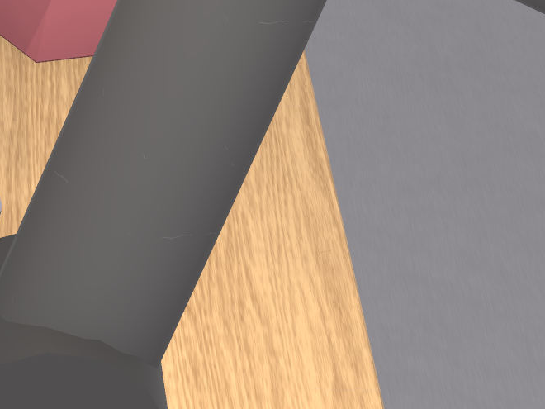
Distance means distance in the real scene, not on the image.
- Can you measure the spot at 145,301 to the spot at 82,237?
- Roughly 0.04m.
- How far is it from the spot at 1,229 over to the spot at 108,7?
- Roughly 0.27m.
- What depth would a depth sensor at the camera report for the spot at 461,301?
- Roughly 3.84m.
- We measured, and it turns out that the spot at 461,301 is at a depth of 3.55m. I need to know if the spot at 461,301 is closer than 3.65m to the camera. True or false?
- True.
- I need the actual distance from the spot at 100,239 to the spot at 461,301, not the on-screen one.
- Roughly 2.18m.
